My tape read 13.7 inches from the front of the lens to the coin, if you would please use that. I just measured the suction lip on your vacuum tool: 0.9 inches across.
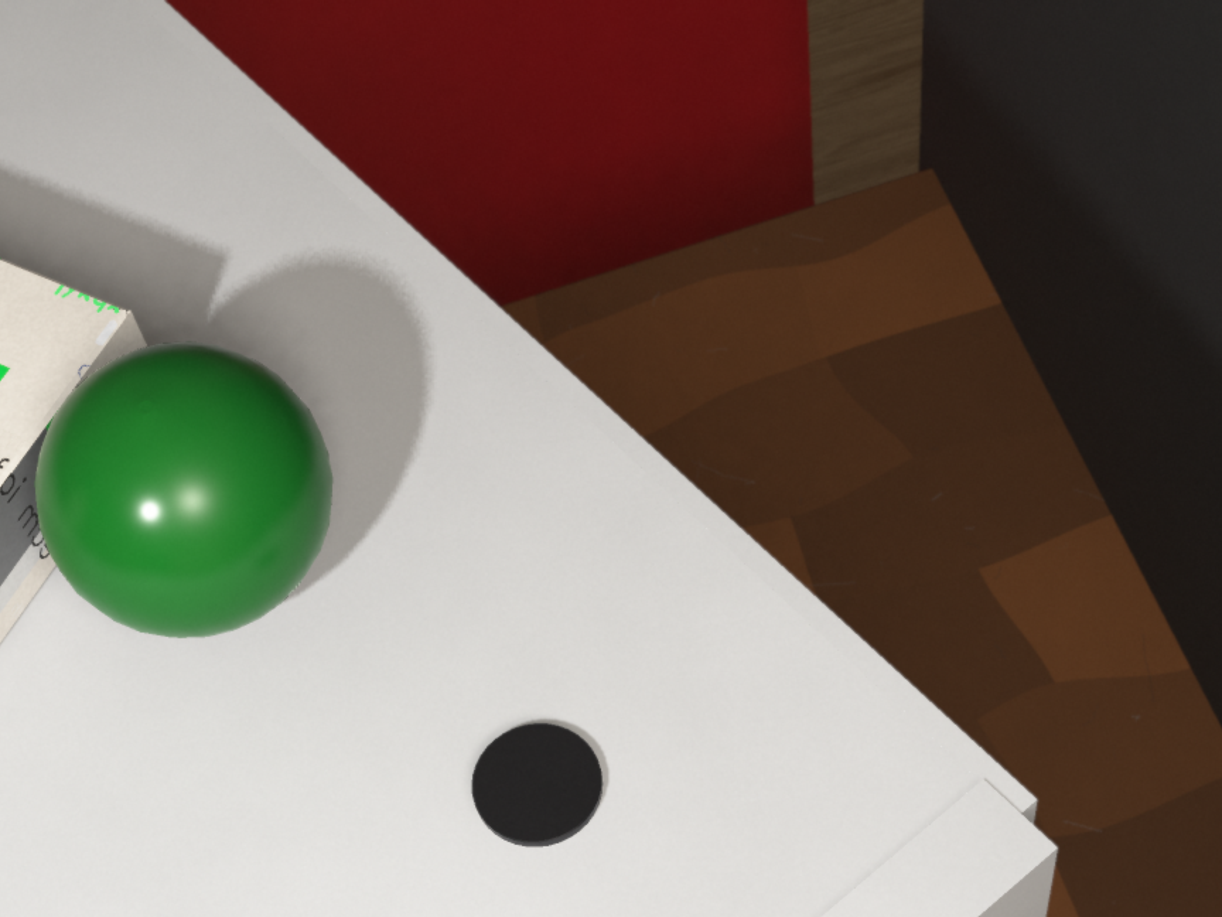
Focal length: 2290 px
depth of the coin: 13.7 inches
